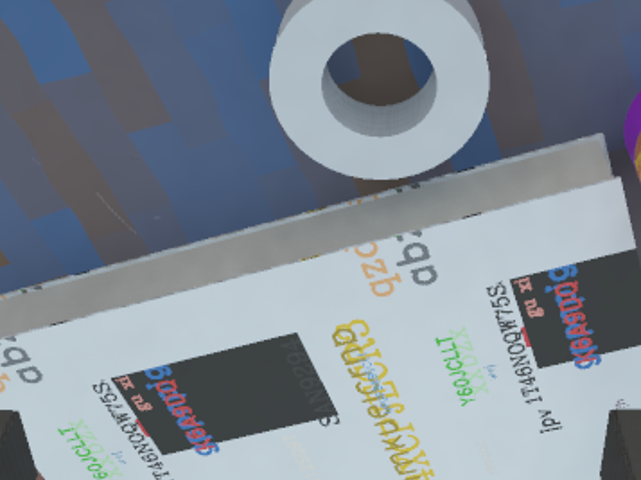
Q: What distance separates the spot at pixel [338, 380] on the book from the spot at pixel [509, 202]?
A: About 8.6 centimeters
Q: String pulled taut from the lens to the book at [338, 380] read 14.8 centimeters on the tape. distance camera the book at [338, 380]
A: 14.8 centimeters
